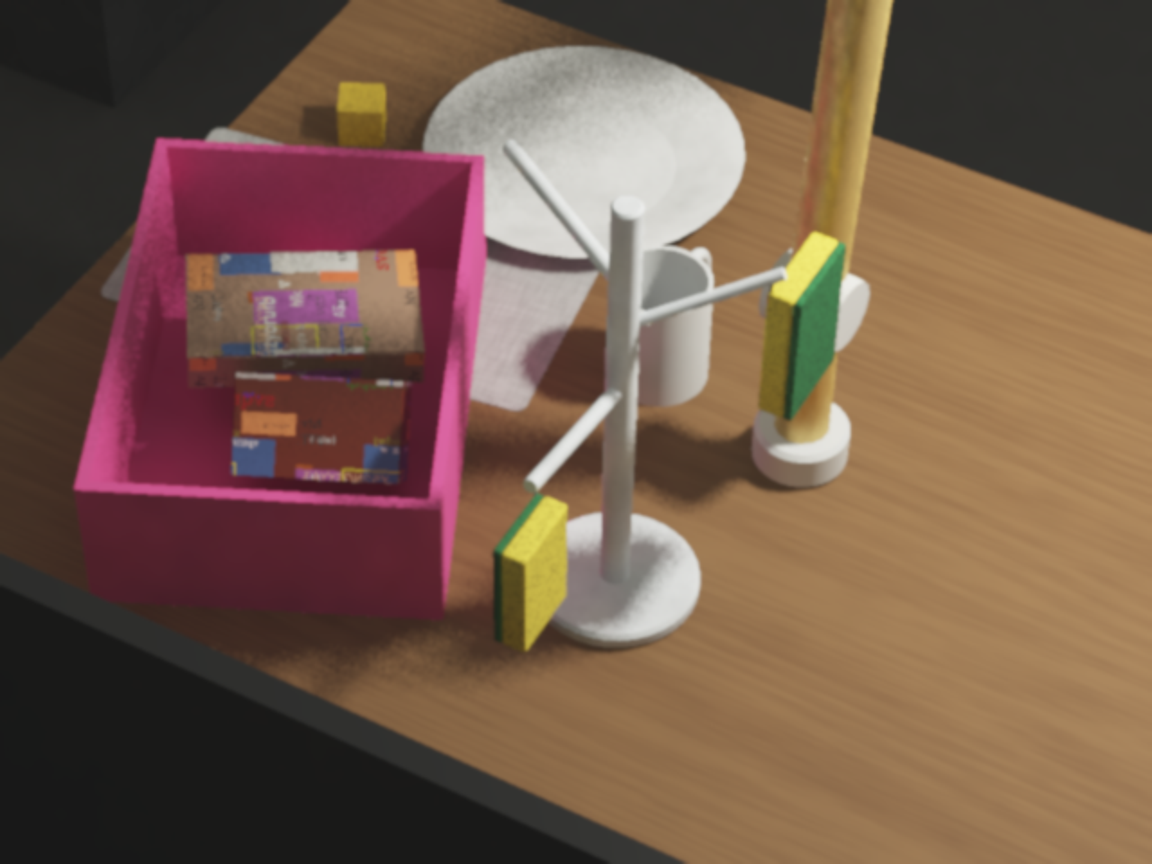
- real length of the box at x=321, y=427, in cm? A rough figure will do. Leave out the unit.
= 13
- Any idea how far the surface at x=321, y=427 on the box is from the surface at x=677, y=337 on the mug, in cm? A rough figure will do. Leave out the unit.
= 29
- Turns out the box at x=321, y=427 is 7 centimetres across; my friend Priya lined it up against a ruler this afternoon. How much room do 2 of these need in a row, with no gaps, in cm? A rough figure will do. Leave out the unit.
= 14
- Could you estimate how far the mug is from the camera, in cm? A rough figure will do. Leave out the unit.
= 223
